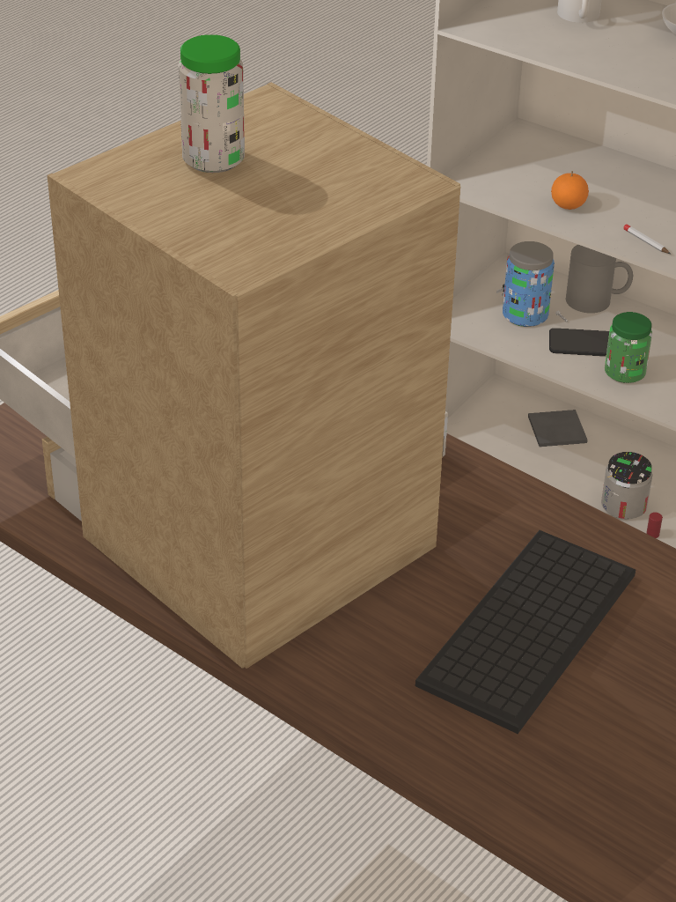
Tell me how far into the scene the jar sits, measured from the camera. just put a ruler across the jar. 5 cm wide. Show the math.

True span ~ 5.0 cm (as stated)
Edges: (181, 104), (243, 102)
Span in pixels = sqrt((243 - 181)**2 + (104 - 102)**2) = 62 px
Focal length ~ 1780 px
Depth = focal length * true span / span in pixels = 1780 * 5.0 / 62 = 143.5 cm
